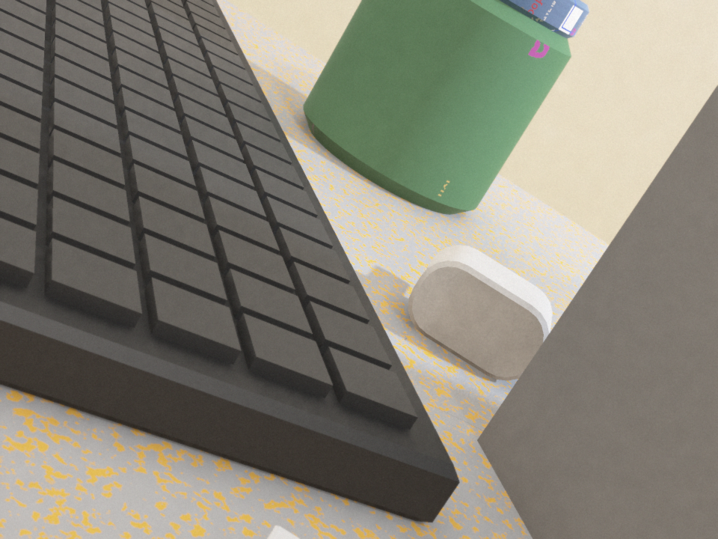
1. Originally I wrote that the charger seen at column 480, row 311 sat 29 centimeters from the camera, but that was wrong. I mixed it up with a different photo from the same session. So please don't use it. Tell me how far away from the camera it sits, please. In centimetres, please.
30.3 centimeters
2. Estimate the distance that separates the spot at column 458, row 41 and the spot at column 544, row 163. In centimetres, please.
317.5 centimeters
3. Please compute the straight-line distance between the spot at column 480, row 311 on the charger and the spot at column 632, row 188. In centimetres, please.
322.9 centimeters
